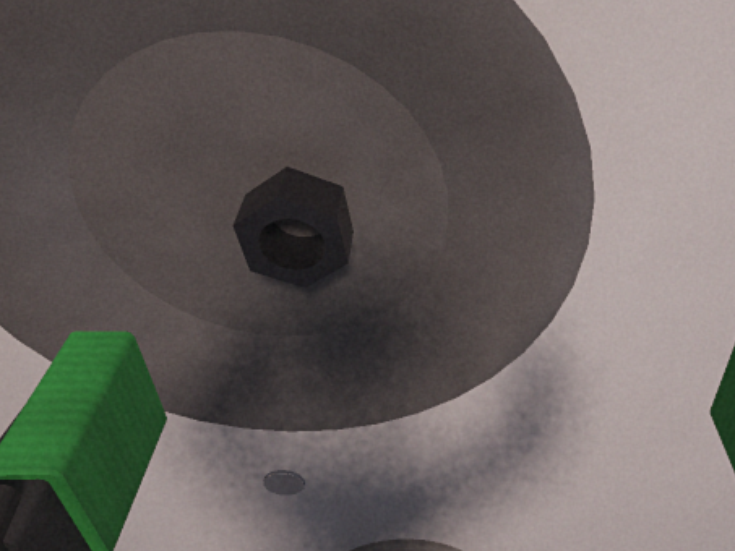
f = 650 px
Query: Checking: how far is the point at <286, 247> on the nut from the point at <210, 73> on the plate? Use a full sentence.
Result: From the point at <286, 247> on the nut to the point at <210, 73> on the plate it is 60 mm.
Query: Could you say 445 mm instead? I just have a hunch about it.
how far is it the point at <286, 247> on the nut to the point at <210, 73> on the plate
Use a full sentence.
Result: Between the point at <286, 247> on the nut and the point at <210, 73> on the plate, the distance is 60 mm.
